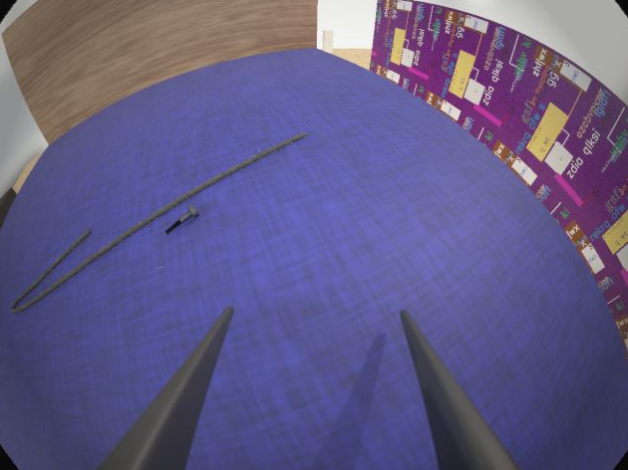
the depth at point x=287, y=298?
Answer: 119 millimeters
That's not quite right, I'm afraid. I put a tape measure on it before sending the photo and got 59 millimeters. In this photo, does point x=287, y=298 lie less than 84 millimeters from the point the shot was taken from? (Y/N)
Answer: Y
